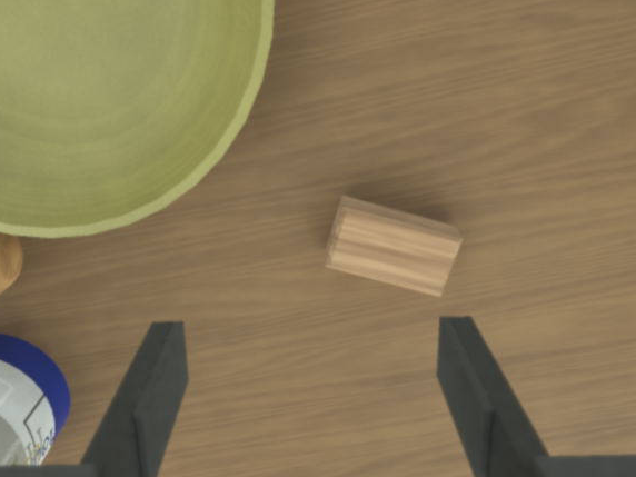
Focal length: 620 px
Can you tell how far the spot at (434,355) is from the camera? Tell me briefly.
Approximately 22.5 cm.
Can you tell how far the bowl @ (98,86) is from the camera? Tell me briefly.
Estimated at 18.8 cm.
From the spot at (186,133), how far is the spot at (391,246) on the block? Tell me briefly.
Just about 7.2 cm.
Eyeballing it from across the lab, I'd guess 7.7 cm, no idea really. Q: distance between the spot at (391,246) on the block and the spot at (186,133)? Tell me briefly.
They're about 7.2 cm apart.
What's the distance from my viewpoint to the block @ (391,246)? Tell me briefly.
Roughly 19.5 cm.
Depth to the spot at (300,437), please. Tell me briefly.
I'd say 23.8 cm.
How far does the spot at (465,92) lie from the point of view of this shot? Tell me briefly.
I'd say 19.2 cm.
